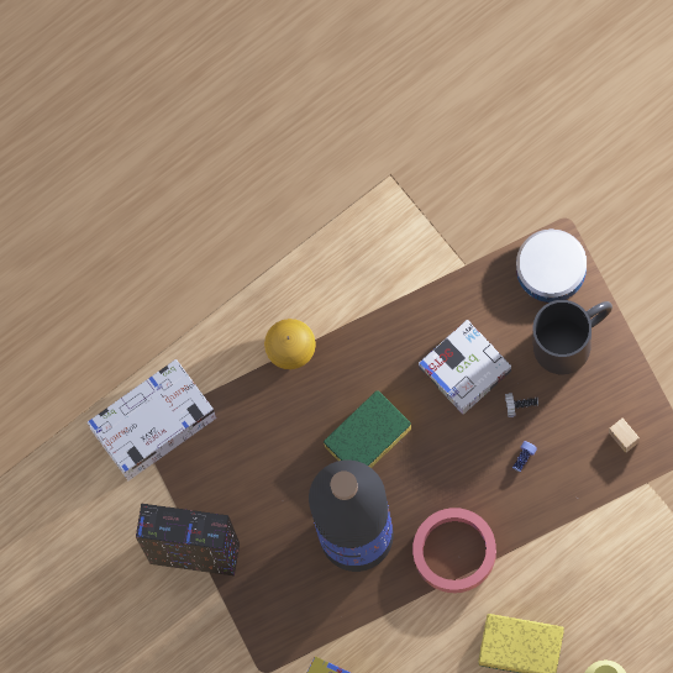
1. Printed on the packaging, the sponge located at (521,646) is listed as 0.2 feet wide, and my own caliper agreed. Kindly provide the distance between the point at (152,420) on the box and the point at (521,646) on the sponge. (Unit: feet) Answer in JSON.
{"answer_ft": 1.6}
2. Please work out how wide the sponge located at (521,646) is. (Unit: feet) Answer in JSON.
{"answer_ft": 0.2}
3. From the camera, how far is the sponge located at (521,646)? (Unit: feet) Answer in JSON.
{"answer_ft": 14.9}
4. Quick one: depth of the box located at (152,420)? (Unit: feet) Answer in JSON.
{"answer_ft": 15}
